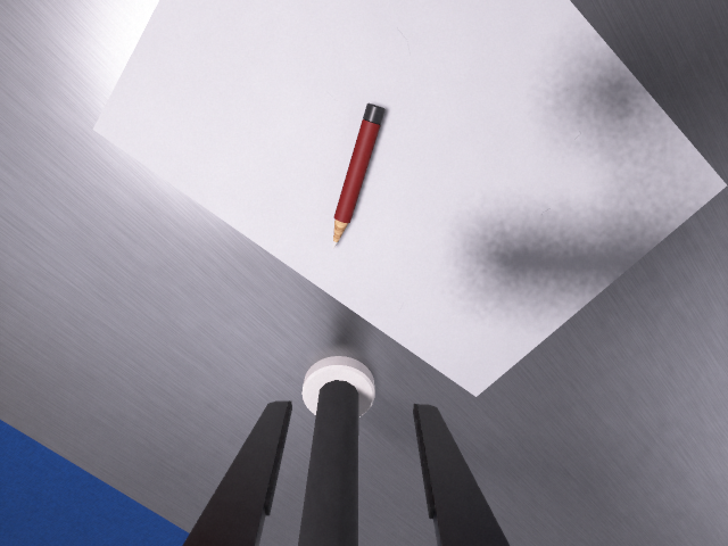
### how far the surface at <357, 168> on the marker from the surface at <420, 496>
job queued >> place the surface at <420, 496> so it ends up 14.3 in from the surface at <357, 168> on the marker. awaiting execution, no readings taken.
The Euclidean distance from the surface at <357, 168> on the marker to the surface at <420, 496> measures 19.5 in.

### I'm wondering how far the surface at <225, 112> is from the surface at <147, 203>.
A straight line from the surface at <147, 203> to the surface at <225, 112> would be 5 in long.

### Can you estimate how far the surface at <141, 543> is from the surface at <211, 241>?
Straight-line distance, the surface at <211, 241> to the surface at <141, 543>: 90.8 in.

